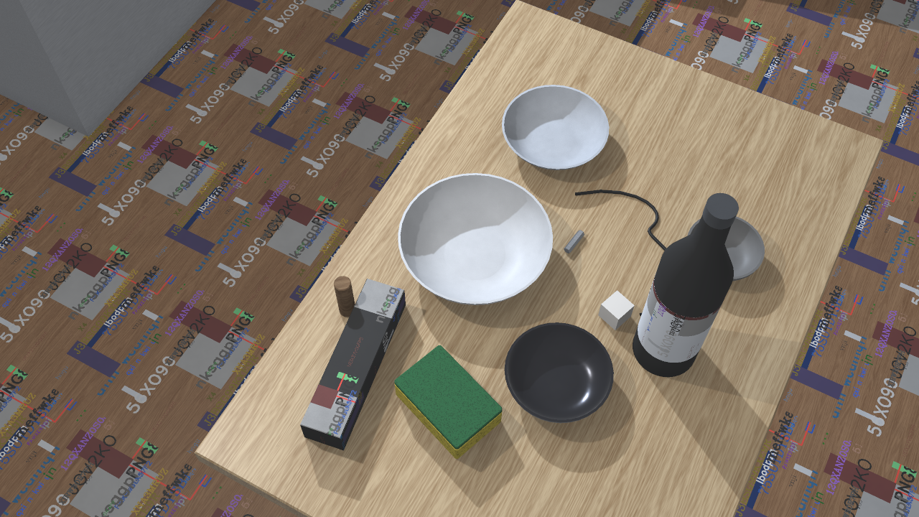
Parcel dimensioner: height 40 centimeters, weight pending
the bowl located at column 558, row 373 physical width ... 12 centimeters
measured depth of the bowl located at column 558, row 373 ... 116 centimeters
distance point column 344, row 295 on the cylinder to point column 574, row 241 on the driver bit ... 30 centimeters
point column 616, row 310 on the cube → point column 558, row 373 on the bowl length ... 10 centimeters
